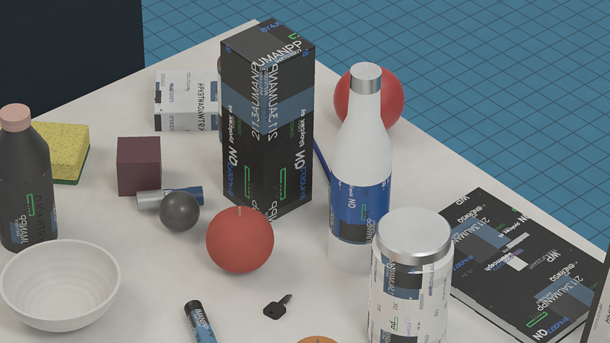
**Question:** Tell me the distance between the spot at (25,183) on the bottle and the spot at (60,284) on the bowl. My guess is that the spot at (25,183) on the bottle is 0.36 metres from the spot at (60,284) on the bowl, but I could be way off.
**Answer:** Approx. 0.11 metres

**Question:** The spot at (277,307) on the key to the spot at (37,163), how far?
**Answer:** Approx. 0.28 metres

